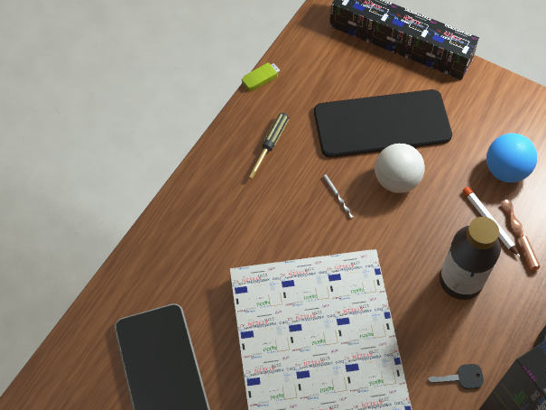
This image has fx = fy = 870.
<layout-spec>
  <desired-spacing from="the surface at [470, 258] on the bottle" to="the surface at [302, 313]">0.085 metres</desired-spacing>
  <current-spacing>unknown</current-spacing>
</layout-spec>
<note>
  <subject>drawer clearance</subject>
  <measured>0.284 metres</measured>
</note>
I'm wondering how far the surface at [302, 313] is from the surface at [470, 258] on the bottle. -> 0.184 metres
